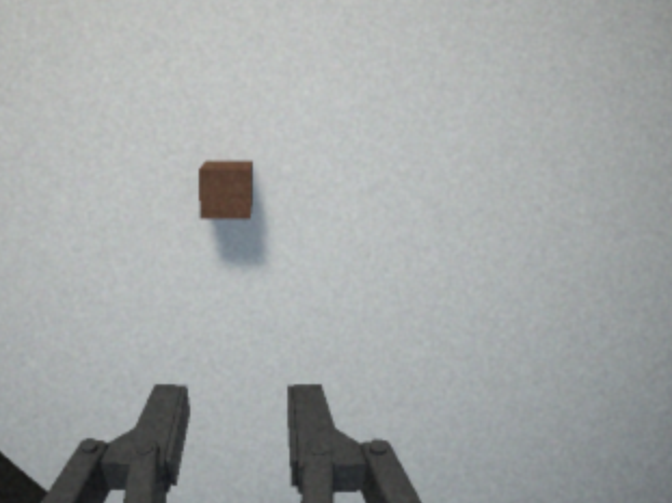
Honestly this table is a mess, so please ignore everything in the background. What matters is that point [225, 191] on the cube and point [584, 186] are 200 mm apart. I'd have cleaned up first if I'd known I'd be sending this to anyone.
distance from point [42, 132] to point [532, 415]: 362 mm
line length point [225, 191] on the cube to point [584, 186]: 200 mm
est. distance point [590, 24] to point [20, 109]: 303 mm
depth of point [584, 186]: 247 mm
